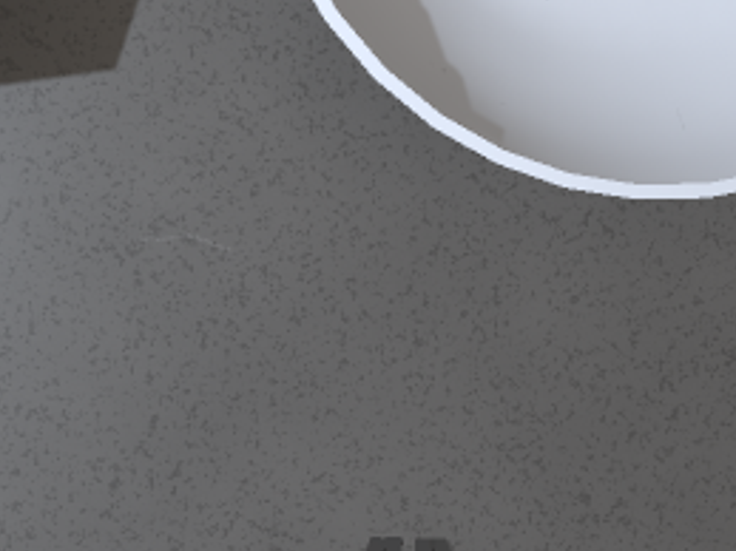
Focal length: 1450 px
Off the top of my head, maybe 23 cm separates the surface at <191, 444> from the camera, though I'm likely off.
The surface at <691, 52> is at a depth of 32 cm.
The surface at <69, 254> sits 32 cm from the camera.
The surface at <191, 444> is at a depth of 33 cm.
